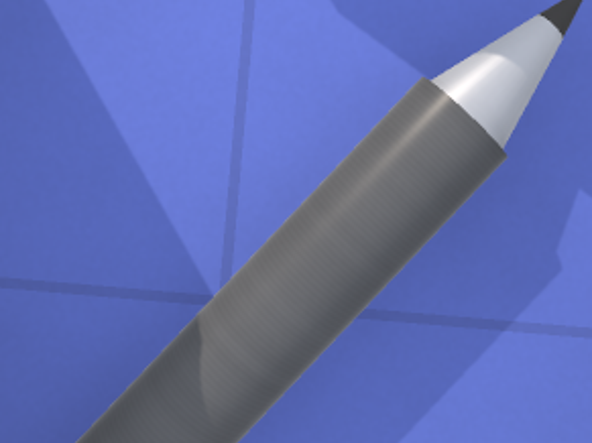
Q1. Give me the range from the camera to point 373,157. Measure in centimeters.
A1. 7.8

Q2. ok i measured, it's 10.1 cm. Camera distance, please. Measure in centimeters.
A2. 10.1

